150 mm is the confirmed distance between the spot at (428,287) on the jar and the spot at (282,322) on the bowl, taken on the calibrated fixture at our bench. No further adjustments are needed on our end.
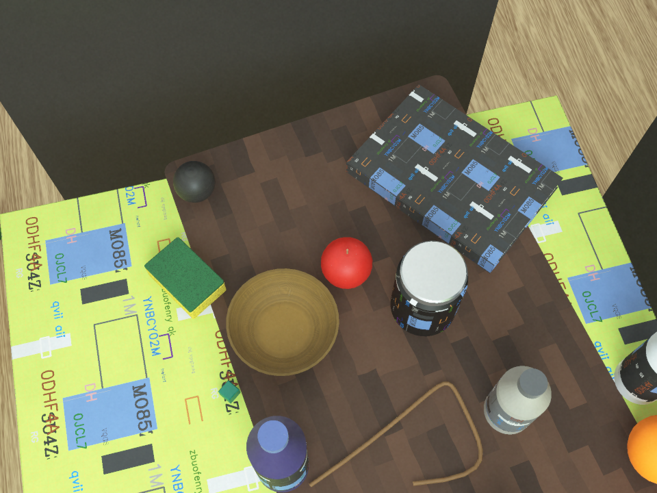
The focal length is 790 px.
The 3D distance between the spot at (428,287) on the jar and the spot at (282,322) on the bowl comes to 150 mm.
